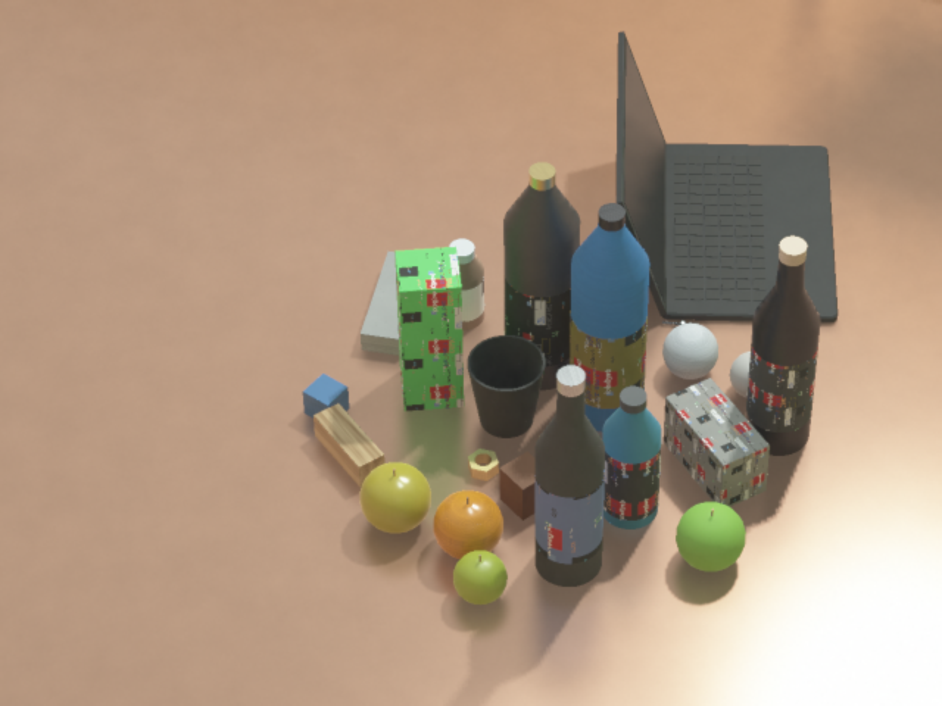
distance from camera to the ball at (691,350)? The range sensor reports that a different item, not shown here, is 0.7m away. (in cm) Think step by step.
Actual size: about 6.4 cm
Opposite edges: (663, 351), (717, 351)
Apparent size = 717 - 663 = 54 px
Focal length: about 2960 px
Distance from the camera = focal length * actual size / apparent size = 2960 * 6.4 / 54 = 350.8 cm
